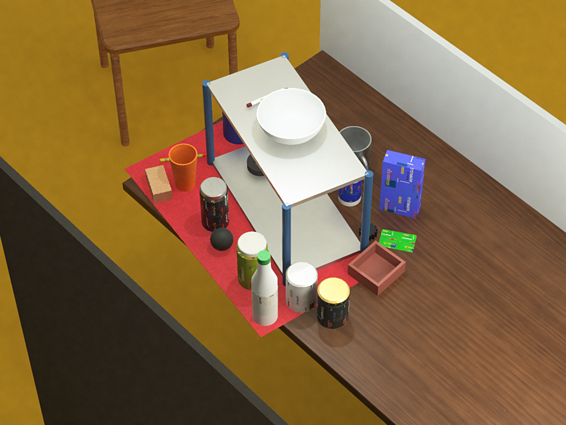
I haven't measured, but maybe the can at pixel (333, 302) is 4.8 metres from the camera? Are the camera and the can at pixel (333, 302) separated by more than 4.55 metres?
nope
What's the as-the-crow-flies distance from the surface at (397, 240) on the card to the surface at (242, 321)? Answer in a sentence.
Taking depth into account, the surface at (397, 240) on the card and the surface at (242, 321) are 1.05 metres apart.
